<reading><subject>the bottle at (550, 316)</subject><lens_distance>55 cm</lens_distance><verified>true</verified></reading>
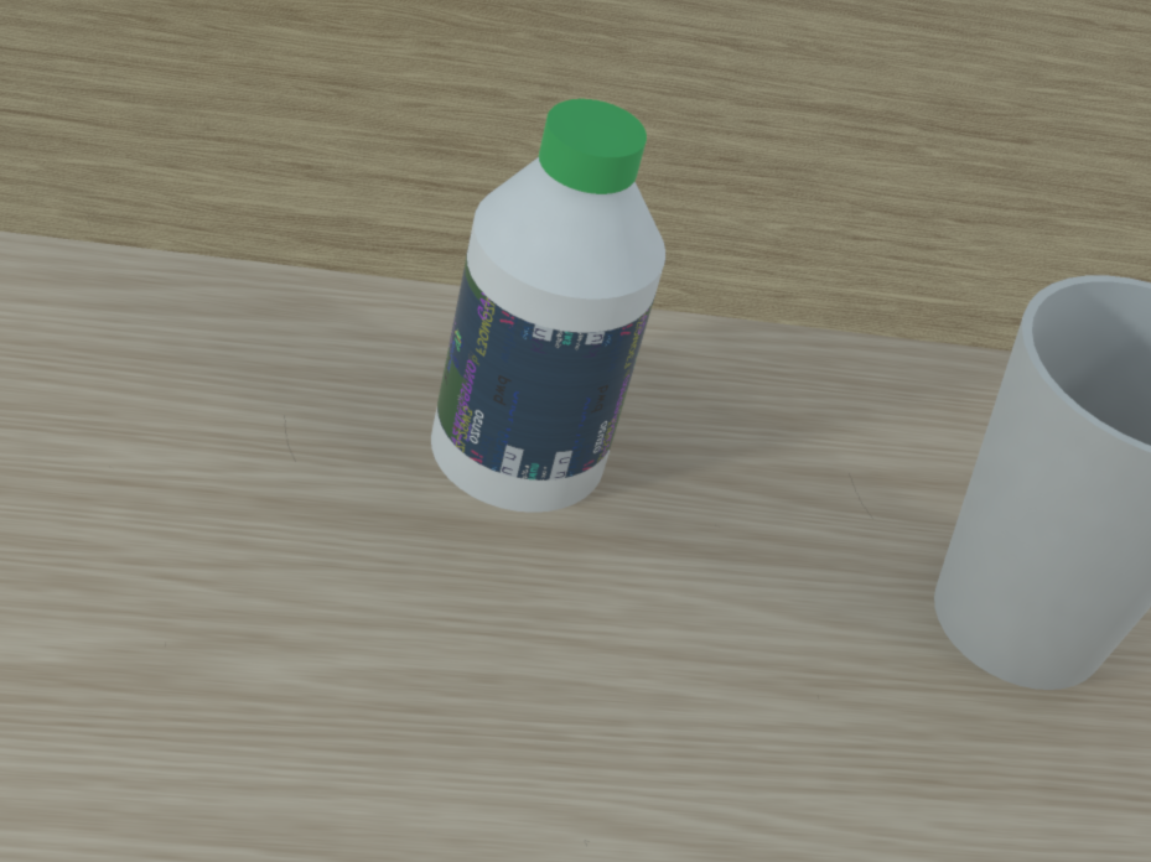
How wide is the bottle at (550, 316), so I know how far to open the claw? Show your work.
Distance from the camera = 55.0 cm (from the question)
Edge pixels: (463, 279), (643, 330)
Size in pixels = sqrt((643 - 463)^2 + (330 - 279)^2) = 187 px
Focal length: about 1790 px
Physical size = distance from the camera * size in pixels / focal length = 55.0 * 187 / 1790 = 5.7 cm
